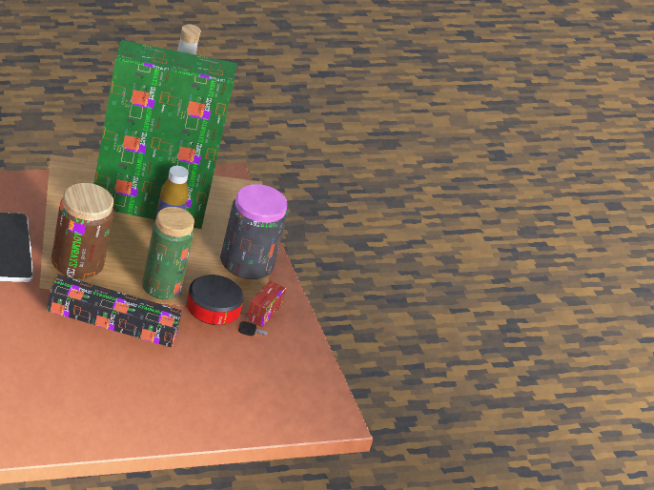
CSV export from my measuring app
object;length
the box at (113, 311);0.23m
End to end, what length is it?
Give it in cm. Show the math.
Real size = 23.0 cm (given)
So the length is 23.0 cm.
